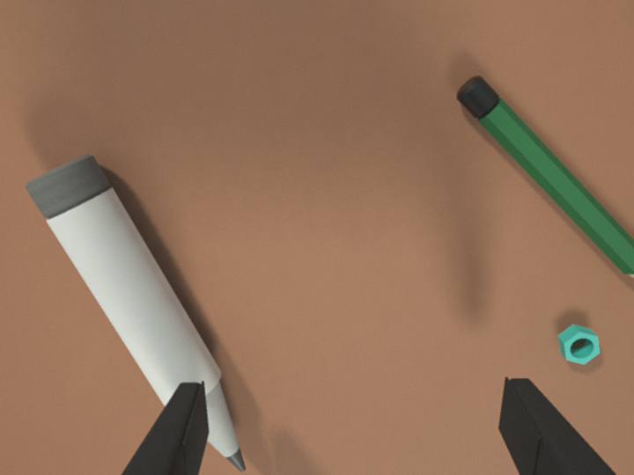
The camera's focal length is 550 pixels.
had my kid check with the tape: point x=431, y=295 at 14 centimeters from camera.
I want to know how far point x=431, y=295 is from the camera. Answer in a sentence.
The depth is 14 centimeters.

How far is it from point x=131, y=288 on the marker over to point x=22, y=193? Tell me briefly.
Straight line: 3.8 centimeters.

